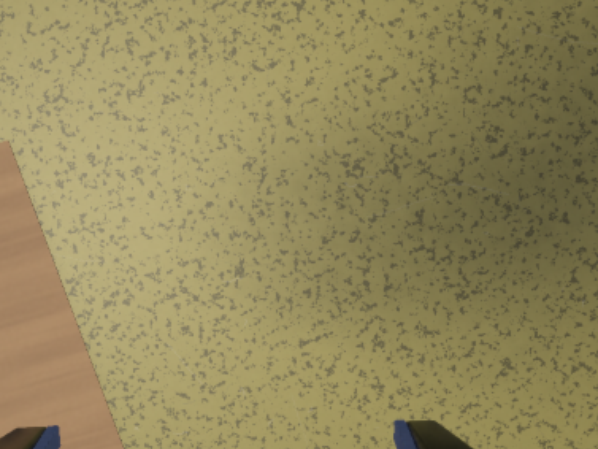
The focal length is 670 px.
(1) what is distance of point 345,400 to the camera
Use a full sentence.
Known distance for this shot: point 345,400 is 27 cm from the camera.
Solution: Relative to the camera, point 345,400 sits at a depth of 27 cm.
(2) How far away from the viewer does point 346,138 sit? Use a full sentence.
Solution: Along the camera's viewing axis, point 346,138 is 25.2 cm out.
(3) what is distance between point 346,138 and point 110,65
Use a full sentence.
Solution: Taking depth into account, point 346,138 and point 110,65 are 9.1 cm apart.
